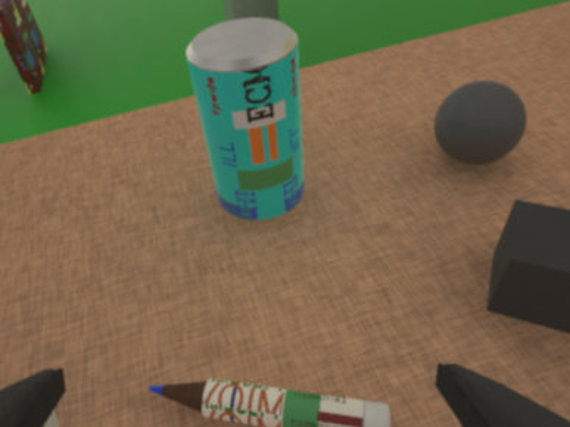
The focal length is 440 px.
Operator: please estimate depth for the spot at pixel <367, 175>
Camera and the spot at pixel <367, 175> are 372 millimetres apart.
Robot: 372 millimetres
